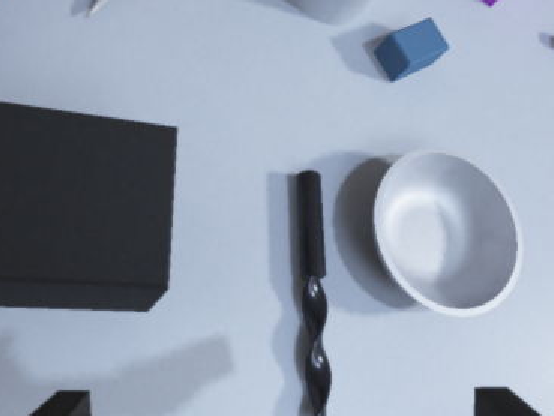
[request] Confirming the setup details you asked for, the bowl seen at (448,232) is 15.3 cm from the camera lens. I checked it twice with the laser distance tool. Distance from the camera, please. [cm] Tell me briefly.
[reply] Depth: 15.3 cm.
